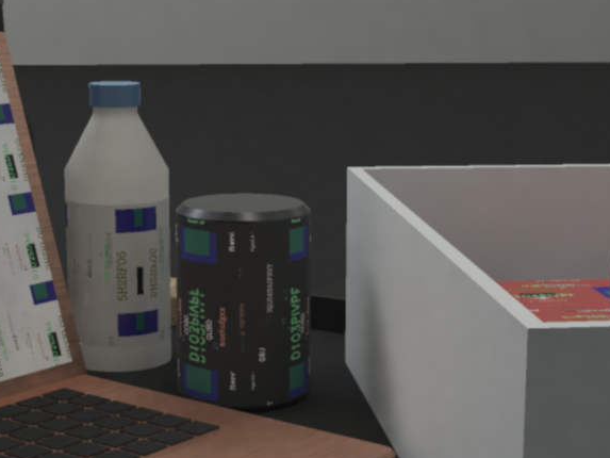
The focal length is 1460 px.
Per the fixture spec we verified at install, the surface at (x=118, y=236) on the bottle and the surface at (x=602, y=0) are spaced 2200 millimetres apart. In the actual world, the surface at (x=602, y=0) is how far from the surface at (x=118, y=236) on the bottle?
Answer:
I get 2200 millimetres.
